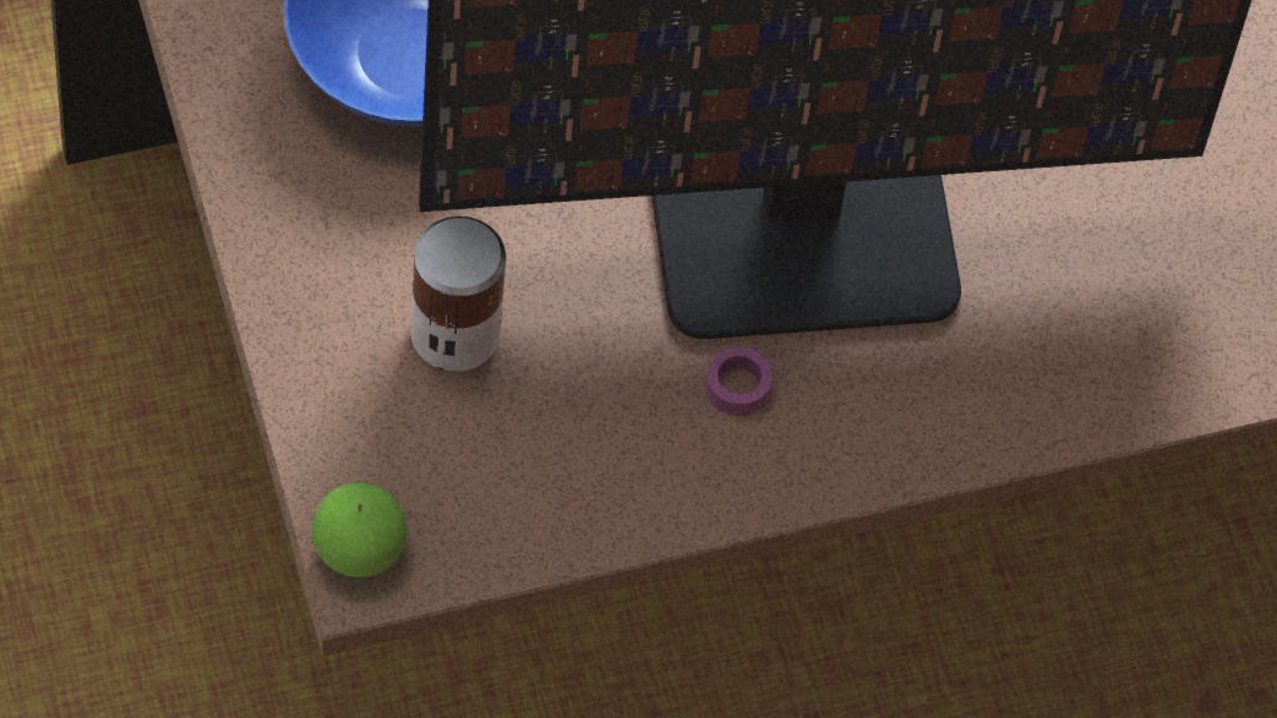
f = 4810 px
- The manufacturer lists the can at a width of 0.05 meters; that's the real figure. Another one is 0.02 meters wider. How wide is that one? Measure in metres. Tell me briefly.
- That comes to 0.07 meters.
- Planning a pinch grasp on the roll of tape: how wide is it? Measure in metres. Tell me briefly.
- 0.04 meters wide.
